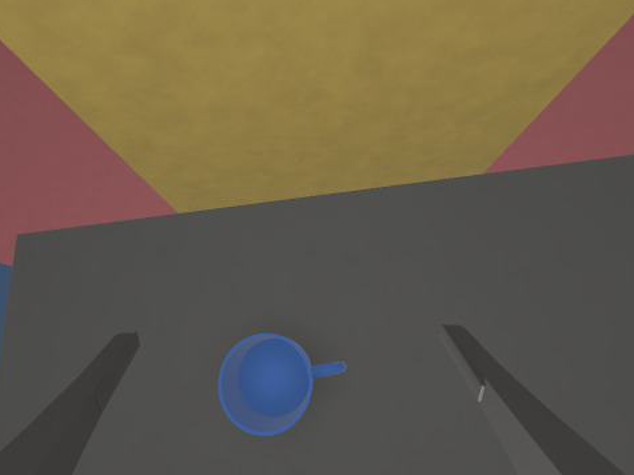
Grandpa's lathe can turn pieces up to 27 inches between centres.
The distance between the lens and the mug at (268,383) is 16 inches.
